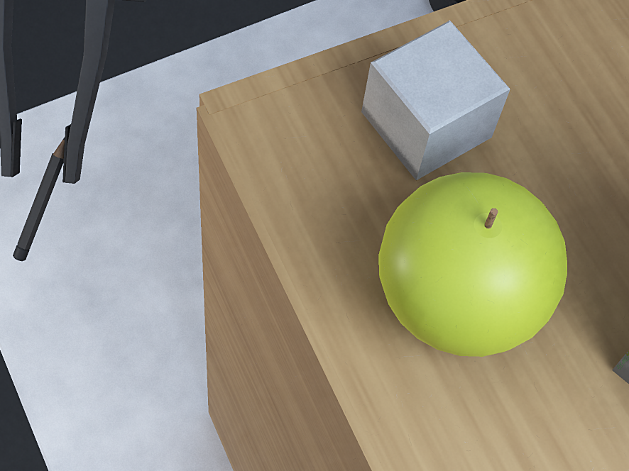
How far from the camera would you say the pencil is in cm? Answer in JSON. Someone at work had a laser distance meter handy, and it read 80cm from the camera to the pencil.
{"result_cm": 80}
